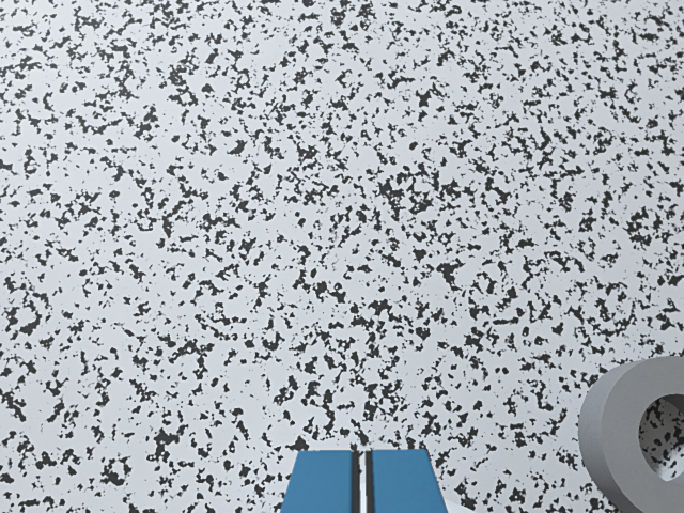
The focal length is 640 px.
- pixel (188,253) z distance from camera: 25 cm
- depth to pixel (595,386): 24.6 cm
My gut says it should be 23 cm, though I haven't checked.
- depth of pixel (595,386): 24.6 cm
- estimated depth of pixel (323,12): 28.3 cm
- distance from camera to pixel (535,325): 25.4 cm
